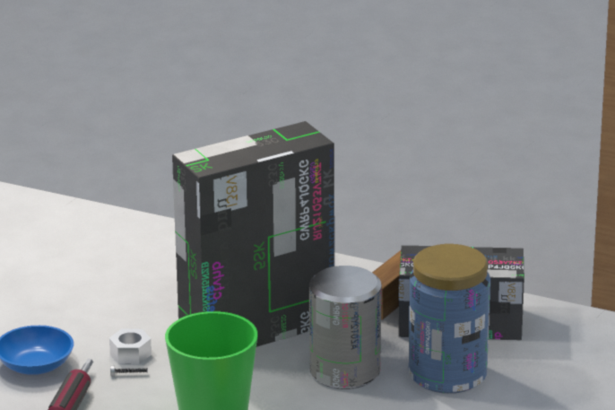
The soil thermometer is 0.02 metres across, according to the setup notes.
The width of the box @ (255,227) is 0.17 metres.
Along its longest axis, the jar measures 0.15 metres.
